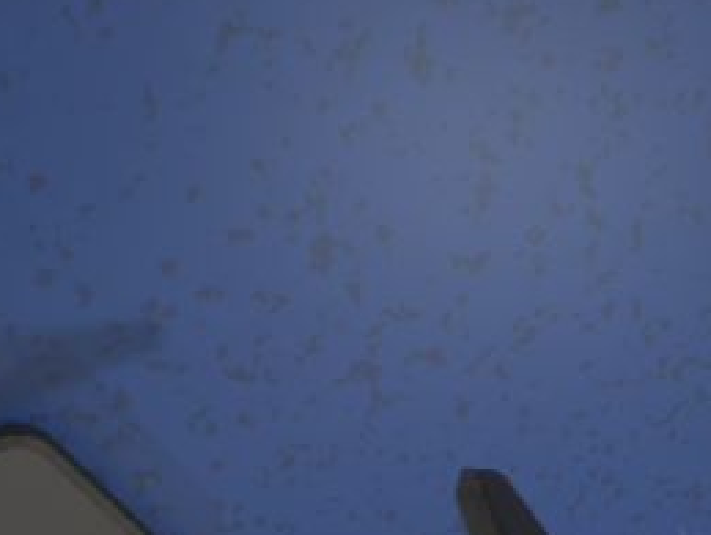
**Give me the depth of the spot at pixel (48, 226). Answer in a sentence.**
I'd say 13.8 centimeters.

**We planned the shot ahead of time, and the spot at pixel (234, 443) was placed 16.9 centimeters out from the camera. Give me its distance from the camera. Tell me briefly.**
From what you told me, 16.9 centimeters.

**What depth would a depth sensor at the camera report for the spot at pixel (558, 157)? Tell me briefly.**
17.8 centimeters.

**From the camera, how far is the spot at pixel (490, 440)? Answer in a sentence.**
The camera is 19.8 centimeters from the spot at pixel (490, 440).

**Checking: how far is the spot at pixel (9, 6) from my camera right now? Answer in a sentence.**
The camera is 12.5 centimeters from the spot at pixel (9, 6).

